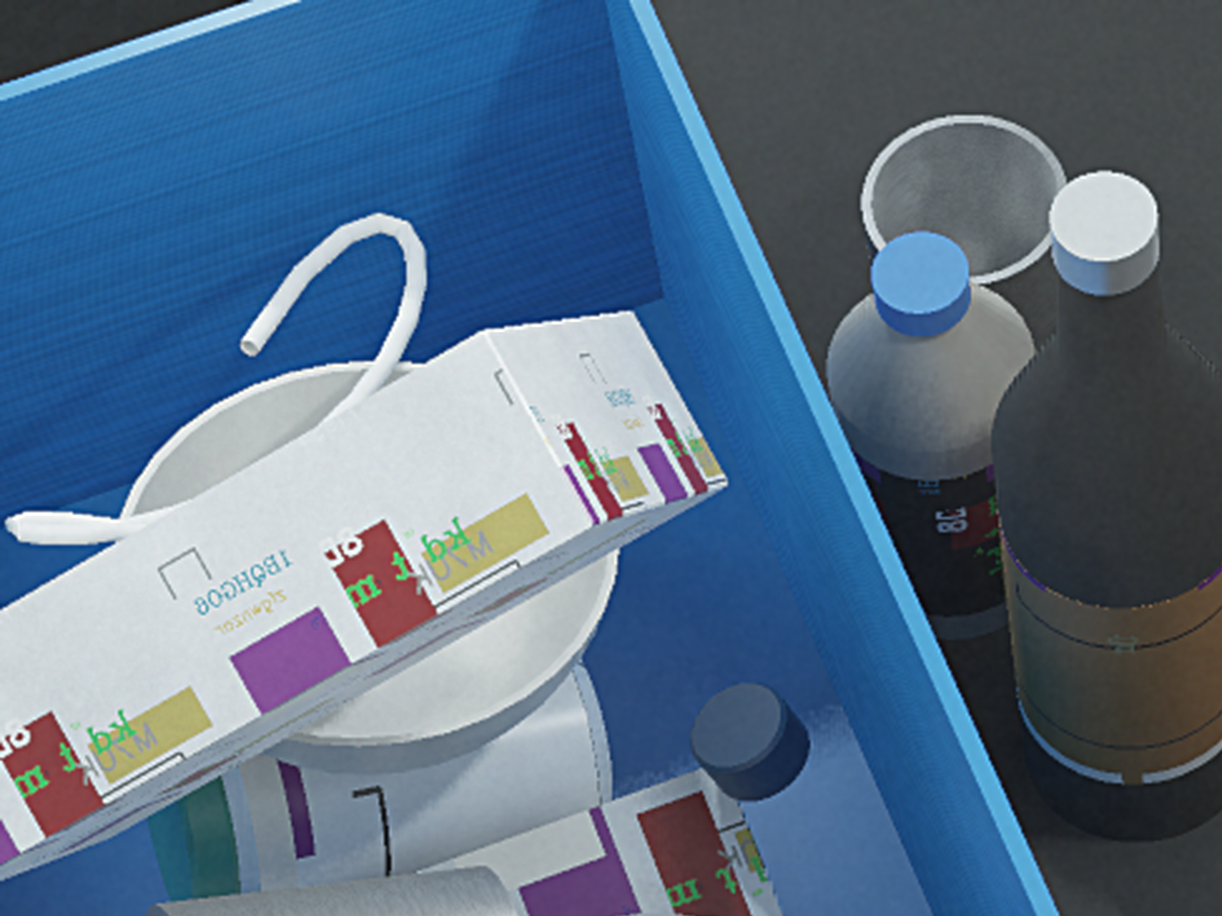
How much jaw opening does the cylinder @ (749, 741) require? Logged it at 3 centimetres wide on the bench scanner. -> 3 centimetres
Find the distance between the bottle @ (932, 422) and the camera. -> 159 centimetres
